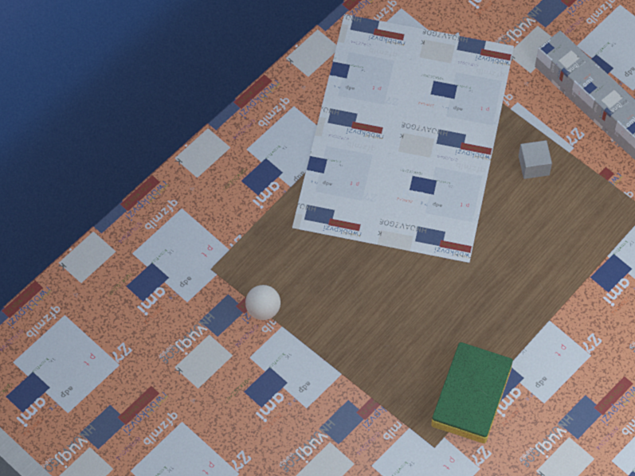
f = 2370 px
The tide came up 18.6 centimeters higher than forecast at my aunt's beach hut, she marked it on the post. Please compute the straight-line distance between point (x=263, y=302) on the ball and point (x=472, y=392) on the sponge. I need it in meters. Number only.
0.26
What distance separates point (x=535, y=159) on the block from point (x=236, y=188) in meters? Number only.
0.35
